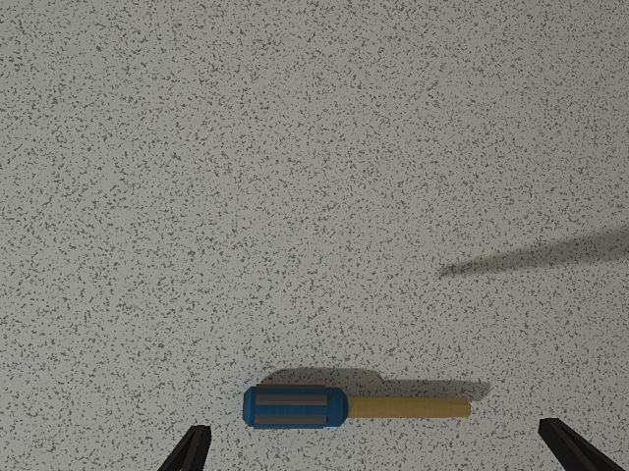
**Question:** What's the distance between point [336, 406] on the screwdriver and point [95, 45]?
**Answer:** About 19.1 cm

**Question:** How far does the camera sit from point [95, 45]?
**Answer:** About 18.9 cm

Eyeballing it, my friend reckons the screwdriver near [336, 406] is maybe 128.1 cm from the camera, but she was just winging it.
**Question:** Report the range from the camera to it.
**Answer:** About 17.8 cm

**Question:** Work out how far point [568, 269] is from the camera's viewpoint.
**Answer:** About 21.7 cm

